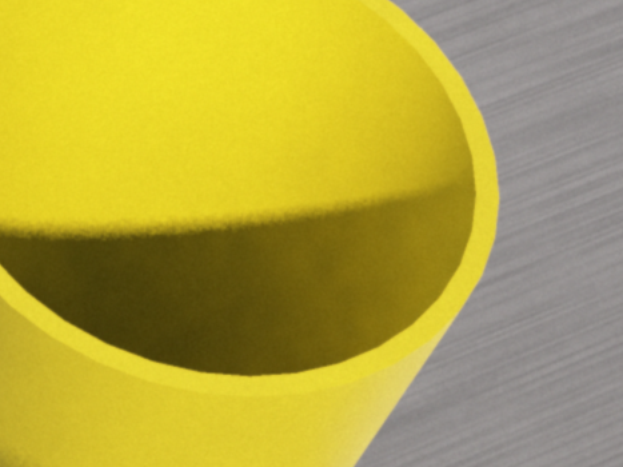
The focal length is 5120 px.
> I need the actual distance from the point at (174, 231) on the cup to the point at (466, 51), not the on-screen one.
About 0.097 meters
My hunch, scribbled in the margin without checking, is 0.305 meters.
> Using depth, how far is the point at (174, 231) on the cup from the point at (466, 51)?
About 0.097 meters
